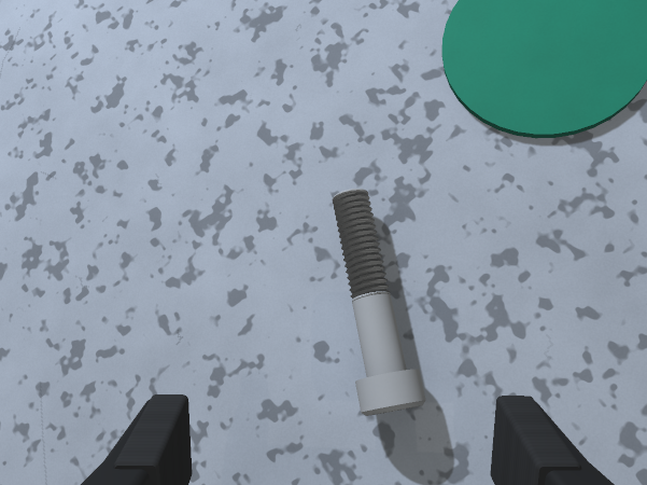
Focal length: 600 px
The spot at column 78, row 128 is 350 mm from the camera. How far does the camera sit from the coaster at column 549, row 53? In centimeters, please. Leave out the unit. 28.7
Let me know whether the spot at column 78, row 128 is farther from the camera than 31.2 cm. yes
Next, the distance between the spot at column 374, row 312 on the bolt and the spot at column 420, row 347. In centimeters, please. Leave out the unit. 3.1
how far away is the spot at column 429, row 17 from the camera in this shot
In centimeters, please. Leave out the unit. 31.3
